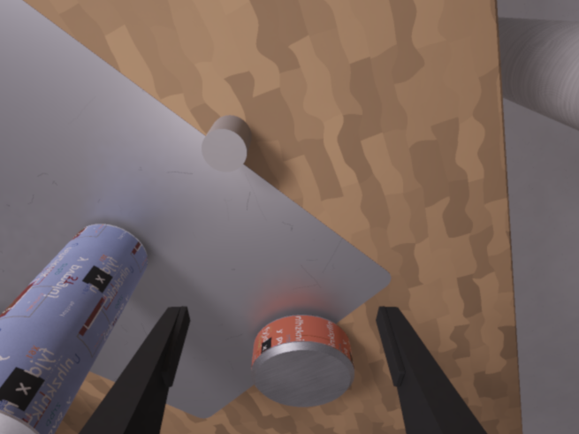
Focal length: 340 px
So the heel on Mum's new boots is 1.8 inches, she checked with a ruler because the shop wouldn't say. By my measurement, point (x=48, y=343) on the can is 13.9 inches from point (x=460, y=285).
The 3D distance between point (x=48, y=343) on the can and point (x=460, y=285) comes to 13.9 inches.
